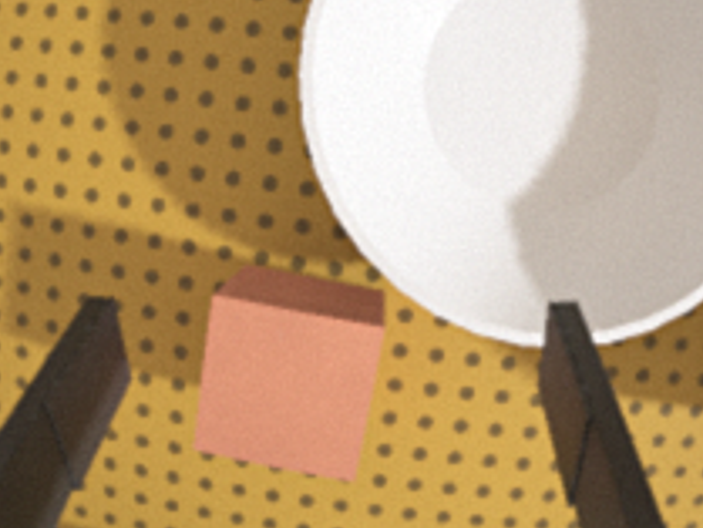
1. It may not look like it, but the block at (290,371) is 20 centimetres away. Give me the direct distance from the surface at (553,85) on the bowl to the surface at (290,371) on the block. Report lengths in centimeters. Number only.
12.4
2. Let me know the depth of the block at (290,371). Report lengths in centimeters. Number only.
20
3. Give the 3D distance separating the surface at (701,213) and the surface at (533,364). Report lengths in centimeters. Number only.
7.9
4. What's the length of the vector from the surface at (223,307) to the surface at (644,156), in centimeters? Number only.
14.6
